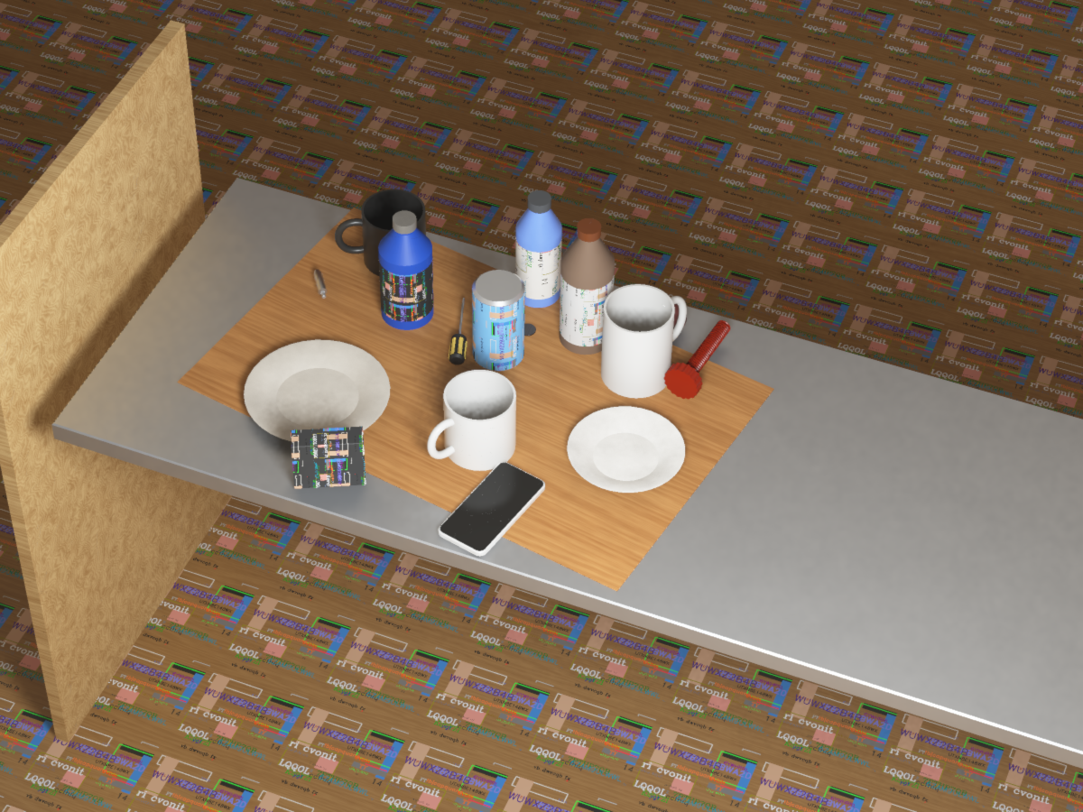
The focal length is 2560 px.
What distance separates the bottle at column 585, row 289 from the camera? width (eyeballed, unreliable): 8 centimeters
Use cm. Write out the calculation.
Actual size ≈ 6.6 cm
Endpoints: (561, 285), (613, 287)
Size in the image = √((613 - 561)² + (287 - 285)²) = 52 px
Distance from the camera = focal length × actual size / size in the image = 2560 × 6.6 / 52 = 324.9 cm
